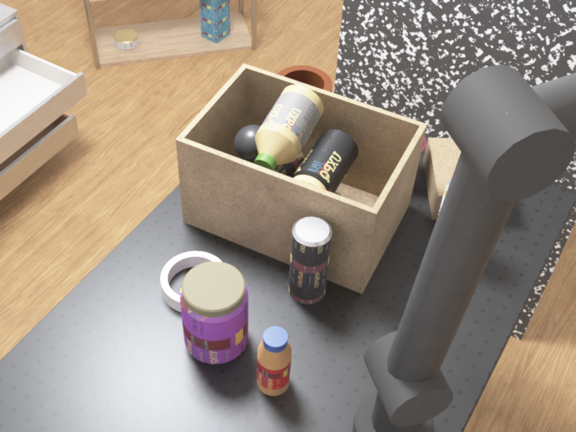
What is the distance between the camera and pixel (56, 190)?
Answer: 222.5 centimetres
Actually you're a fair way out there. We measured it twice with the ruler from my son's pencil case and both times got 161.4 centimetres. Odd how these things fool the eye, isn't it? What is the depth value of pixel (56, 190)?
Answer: 161.4 centimetres
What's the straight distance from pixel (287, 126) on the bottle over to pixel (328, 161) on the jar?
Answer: 5.5 centimetres
